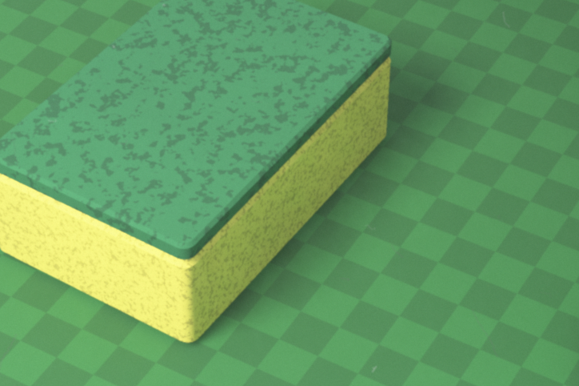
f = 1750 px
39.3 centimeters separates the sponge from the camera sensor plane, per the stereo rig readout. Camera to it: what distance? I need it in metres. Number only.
0.393
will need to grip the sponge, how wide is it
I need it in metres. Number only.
0.064
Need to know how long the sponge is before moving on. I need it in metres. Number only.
0.092
